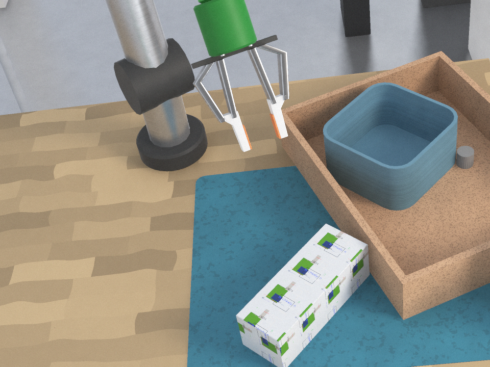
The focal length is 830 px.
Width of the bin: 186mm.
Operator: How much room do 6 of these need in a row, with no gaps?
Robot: 1116mm
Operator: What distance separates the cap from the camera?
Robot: ~1222mm
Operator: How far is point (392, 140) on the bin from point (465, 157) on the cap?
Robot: ~126mm
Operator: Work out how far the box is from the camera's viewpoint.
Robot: ~1034mm
